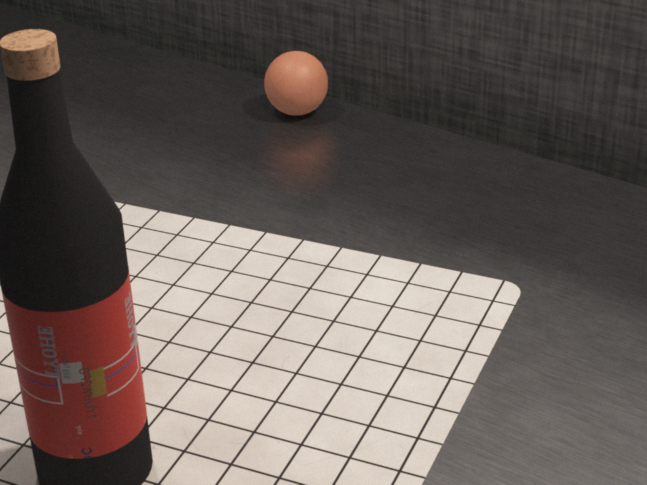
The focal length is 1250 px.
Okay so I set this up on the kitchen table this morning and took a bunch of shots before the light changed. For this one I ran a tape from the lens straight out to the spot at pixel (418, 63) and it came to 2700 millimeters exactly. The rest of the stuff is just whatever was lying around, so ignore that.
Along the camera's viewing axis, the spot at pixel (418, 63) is 2700 millimeters out.
